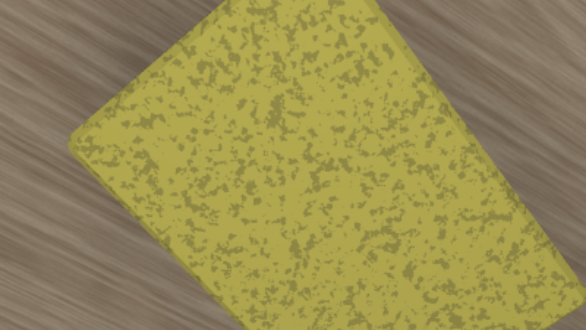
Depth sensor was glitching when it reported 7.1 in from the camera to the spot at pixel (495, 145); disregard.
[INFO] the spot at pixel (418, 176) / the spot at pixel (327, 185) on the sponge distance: 0.8 in
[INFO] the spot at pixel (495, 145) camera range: 7 in
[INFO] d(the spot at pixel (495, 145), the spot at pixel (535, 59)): 1 in
